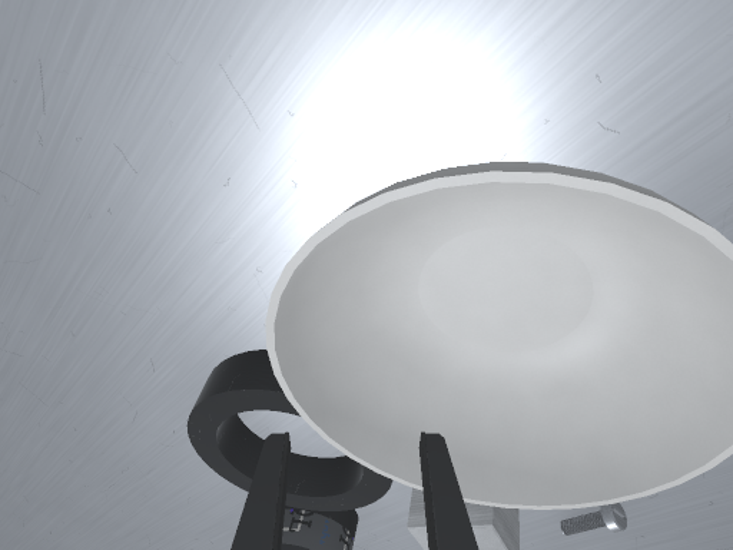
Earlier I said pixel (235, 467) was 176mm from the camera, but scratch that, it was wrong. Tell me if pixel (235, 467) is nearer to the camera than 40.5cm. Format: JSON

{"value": true}

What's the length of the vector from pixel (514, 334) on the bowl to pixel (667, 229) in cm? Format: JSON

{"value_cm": 8}

